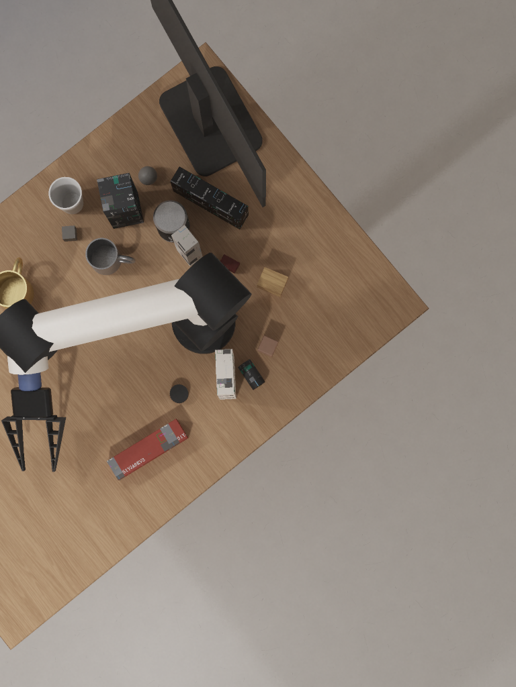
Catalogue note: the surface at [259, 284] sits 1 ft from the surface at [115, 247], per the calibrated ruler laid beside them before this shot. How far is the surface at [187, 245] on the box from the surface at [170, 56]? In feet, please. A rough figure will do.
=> 4
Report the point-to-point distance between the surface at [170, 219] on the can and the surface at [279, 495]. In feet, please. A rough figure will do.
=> 3
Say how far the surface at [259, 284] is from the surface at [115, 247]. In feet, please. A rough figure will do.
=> 1
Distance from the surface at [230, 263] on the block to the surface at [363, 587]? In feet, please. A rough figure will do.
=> 4
